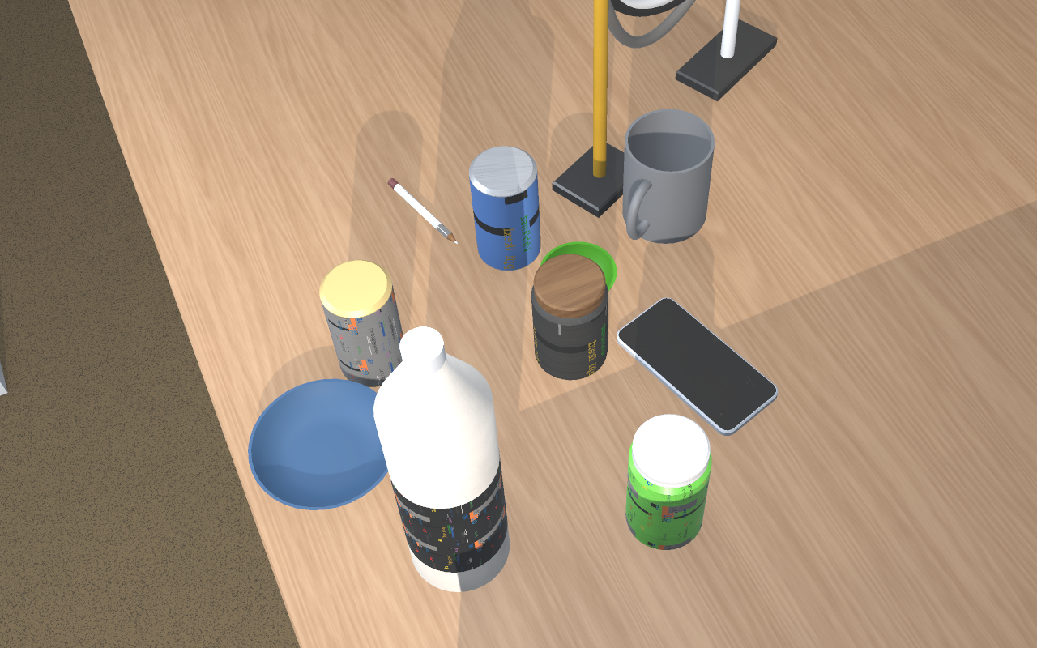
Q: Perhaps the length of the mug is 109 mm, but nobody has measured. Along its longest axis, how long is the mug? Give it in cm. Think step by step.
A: Distance ≈ 126.6 cm
Edge pixels: (664, 243), (671, 110)
Apparent size = √((671 − 664)² + (243 − 110)²) = 133 px
Focal length ≈ 1240 px
Real size = distance × apparent size ÷ focal length = 126.6 × 133 ÷ 1240 = 13.6 cm
